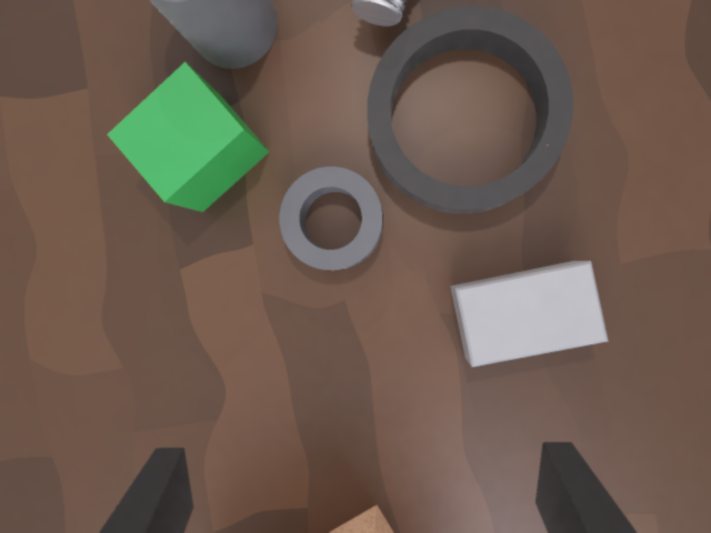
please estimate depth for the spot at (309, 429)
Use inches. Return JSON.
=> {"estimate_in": 11.4}
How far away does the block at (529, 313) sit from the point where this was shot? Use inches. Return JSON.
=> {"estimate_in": 9.9}
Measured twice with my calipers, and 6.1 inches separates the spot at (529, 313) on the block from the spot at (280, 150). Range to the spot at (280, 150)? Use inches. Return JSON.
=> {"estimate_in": 11.4}
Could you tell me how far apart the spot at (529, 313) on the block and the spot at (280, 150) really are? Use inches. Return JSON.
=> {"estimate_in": 6.1}
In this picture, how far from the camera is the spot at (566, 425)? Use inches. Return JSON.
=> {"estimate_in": 10.9}
